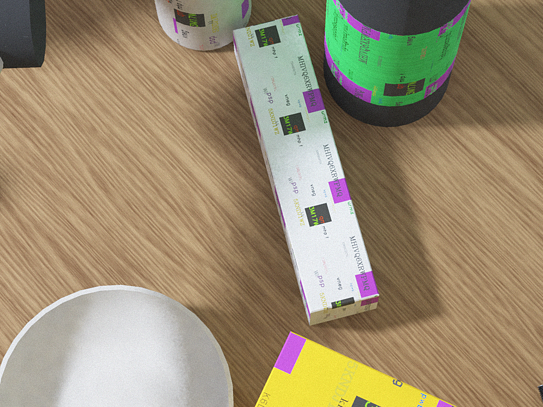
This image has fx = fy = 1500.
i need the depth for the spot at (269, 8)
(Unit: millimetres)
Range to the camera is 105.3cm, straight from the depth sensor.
1053 mm
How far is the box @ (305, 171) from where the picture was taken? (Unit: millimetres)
~977 mm
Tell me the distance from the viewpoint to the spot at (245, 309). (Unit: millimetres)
~989 mm
